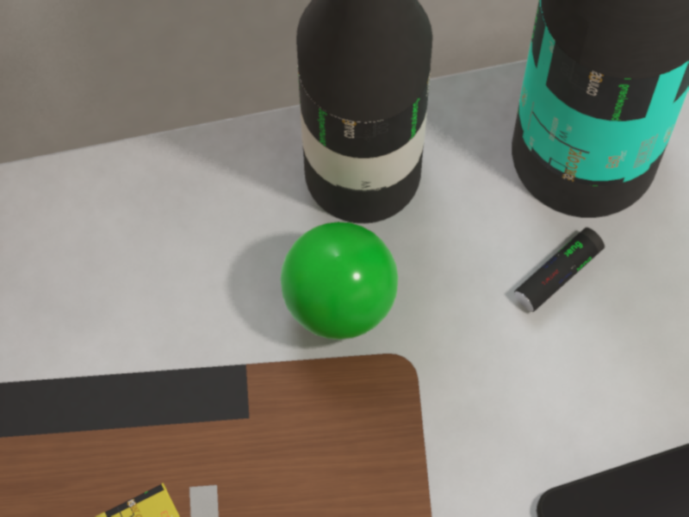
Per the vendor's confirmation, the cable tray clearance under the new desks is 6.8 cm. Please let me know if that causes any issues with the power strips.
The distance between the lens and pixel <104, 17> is 118.8 cm.
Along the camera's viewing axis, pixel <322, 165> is 83.8 cm out.
